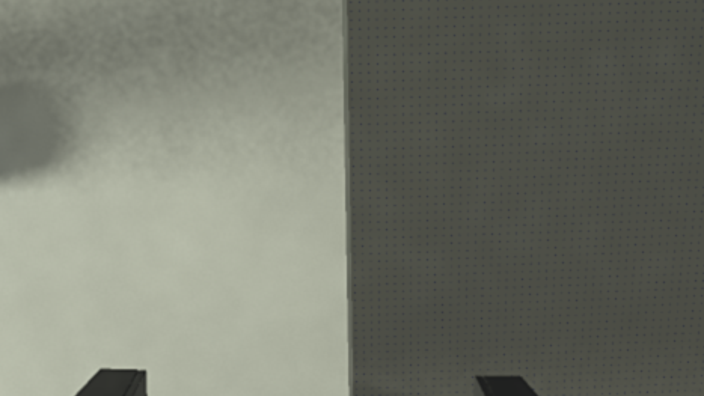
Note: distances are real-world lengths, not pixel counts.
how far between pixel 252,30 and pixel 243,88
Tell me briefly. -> The distance from pixel 252,30 to pixel 243,88 is 21 millimetres.
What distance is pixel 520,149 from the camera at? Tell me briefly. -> Along the camera's viewing axis, pixel 520,149 is 1254 millimetres out.
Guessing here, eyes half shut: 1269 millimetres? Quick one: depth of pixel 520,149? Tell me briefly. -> The z-distance from the camera to pixel 520,149 is 1254 millimetres.
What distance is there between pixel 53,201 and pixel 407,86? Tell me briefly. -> As the crow flies, pixel 53,201 to pixel 407,86 is 958 millimetres.
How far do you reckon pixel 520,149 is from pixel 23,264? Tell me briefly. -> Straight-line distance, pixel 520,149 to pixel 23,264: 1035 millimetres.
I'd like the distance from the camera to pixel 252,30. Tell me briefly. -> The range from the camera to pixel 252,30 is 294 millimetres.
